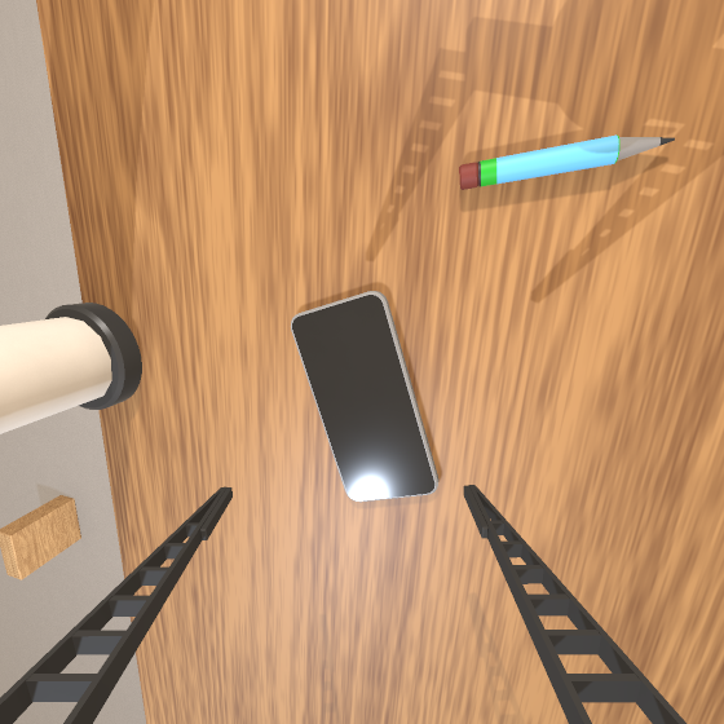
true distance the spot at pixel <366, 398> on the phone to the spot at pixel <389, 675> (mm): 256
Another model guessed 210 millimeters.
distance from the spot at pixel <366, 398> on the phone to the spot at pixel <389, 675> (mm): 256
